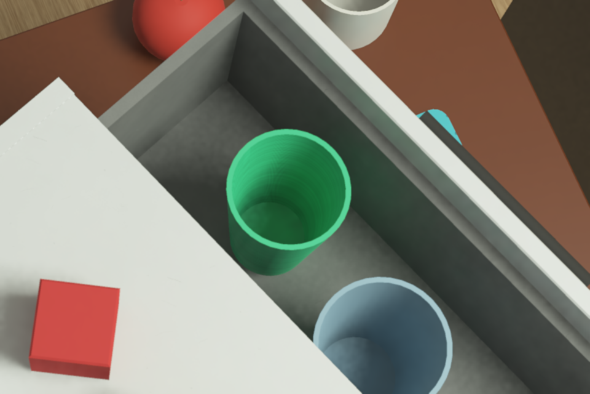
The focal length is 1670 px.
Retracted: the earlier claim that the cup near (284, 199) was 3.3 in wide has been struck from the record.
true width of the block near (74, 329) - 1.6 in
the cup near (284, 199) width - 2.8 in
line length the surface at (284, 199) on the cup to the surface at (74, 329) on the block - 10.3 in
